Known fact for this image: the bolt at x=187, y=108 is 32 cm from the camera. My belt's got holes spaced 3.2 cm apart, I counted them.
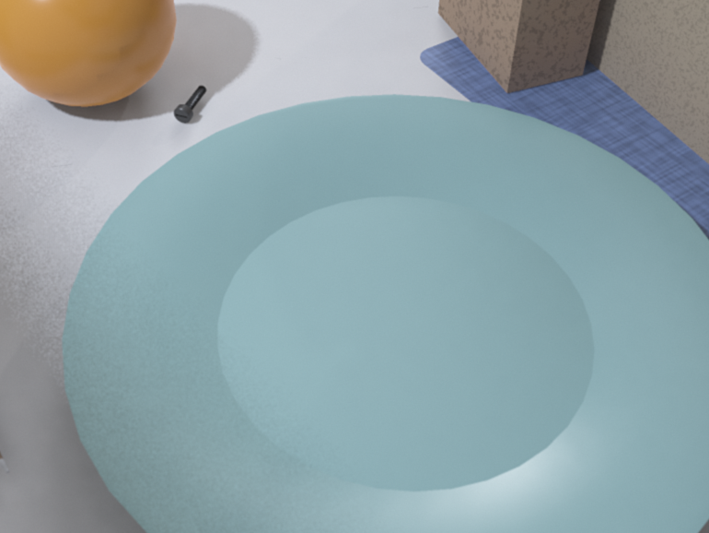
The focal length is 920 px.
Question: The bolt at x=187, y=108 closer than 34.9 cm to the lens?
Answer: Yep.

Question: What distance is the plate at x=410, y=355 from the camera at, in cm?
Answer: Roughly 25.1 cm.

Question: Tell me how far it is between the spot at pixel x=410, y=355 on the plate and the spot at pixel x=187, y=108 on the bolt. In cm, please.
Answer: Roughly 12.9 cm.

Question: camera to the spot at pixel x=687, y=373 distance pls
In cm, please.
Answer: Roughly 23.9 cm.

